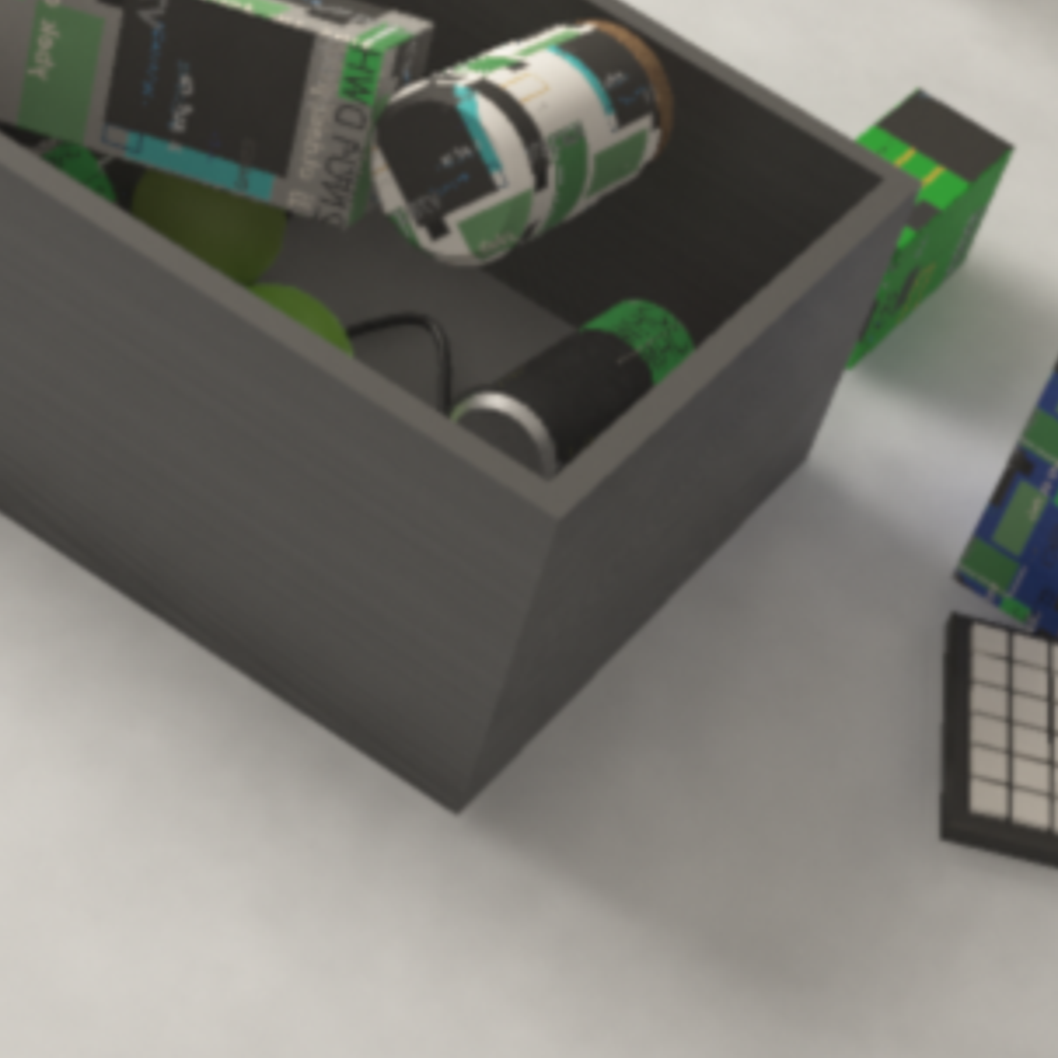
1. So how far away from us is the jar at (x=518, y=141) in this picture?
Its depth is about 1057 mm.
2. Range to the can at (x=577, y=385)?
The camera is 1128 mm from the can at (x=577, y=385).
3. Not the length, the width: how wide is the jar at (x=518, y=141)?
About 70 mm across.
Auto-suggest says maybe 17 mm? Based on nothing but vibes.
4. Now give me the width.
The jar at (x=518, y=141): about 70 mm.
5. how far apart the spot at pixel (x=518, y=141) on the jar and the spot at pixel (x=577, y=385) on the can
My estimate is 116 mm.
